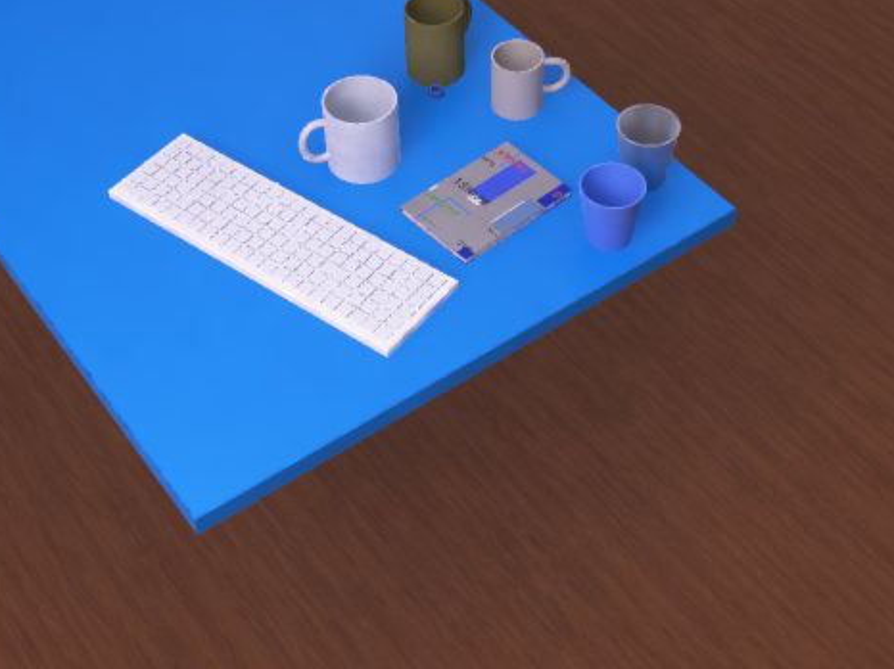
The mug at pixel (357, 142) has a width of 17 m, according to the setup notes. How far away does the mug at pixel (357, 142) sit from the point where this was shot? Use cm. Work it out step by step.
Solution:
17 m can't be right, so I'll go by the picture.
True size ≈ 11.0 cm
Opposite edges: (323, 108), (400, 151)
Apparent size = √((400 − 323)² + (151 − 108)²) = 88 px
Focal length ≈ 1560 px
Depth = focal length × true size / apparent size = 1560 × 11.0 / 88 = 195.0 cm
